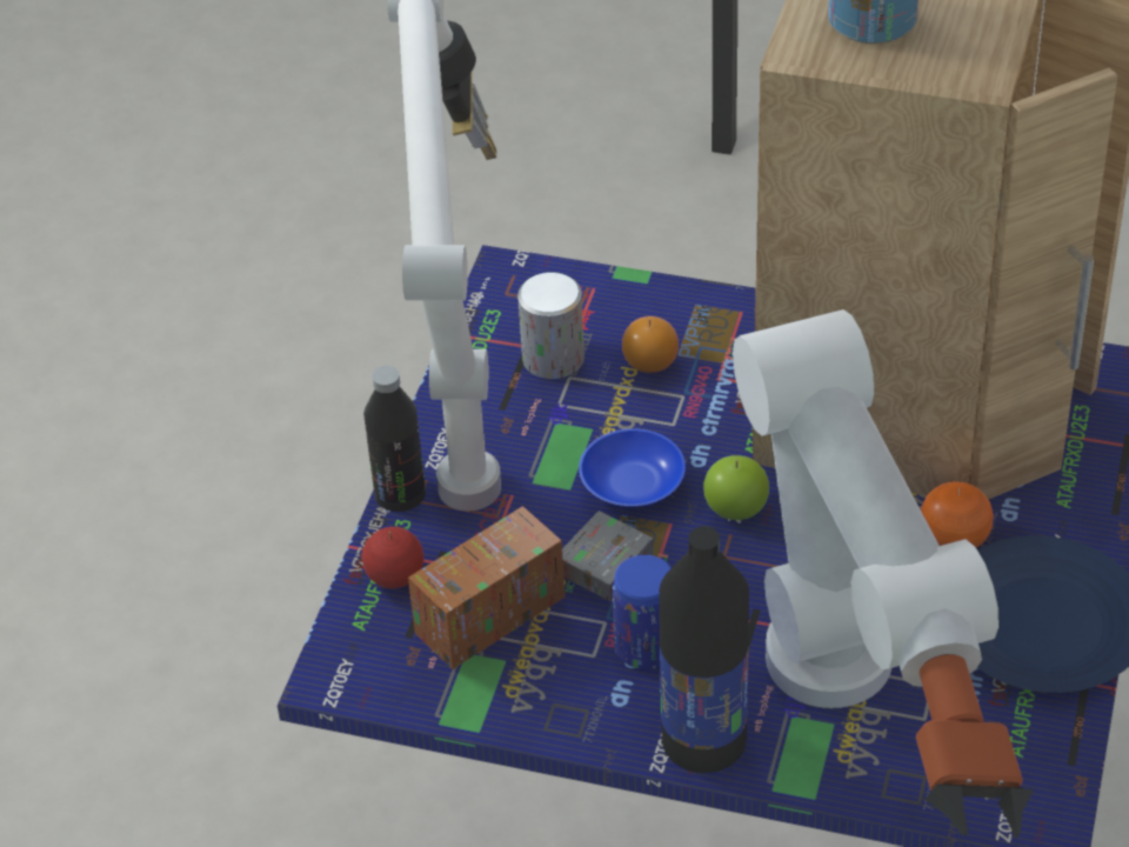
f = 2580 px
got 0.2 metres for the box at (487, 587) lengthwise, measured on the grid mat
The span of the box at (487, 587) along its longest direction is 0.2 metres.
